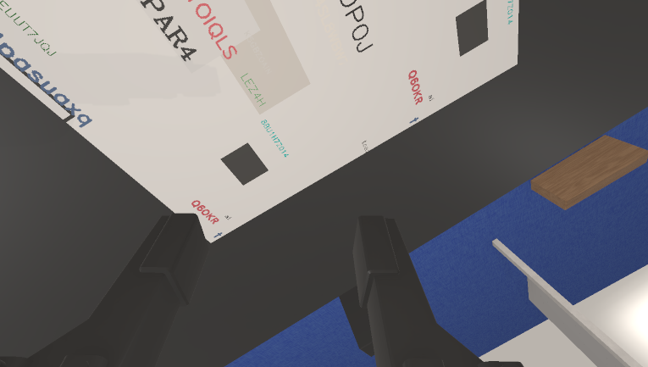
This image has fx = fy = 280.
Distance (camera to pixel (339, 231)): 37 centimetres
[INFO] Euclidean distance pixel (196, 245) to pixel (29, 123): 21 centimetres
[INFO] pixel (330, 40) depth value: 24 centimetres
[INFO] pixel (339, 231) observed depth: 37 centimetres
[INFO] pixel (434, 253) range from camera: 259 centimetres
